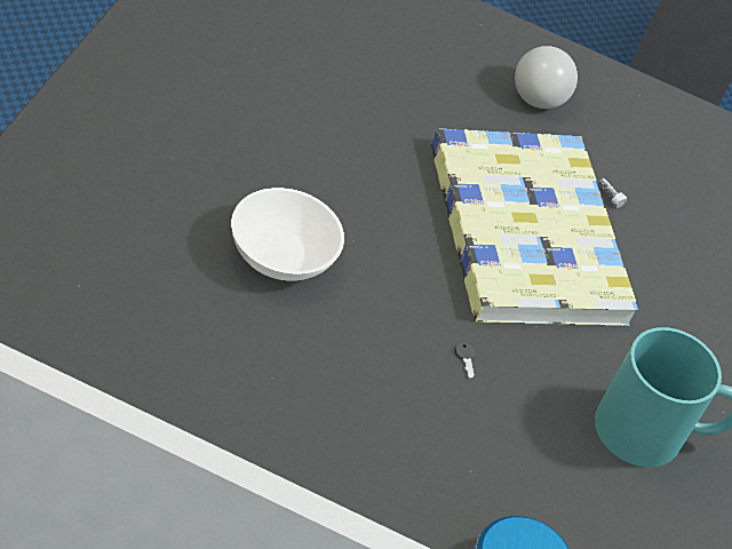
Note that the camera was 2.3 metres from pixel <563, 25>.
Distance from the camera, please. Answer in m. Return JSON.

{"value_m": 2.3}

